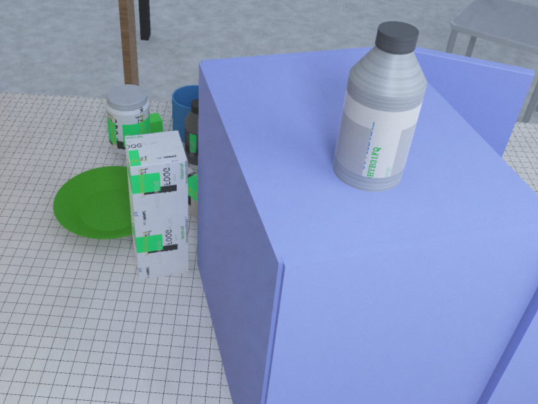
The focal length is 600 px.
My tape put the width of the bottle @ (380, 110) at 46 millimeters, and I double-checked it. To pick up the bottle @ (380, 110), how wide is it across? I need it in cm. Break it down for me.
True size = 4.6 cm (given)
Answer: 4.6 cm
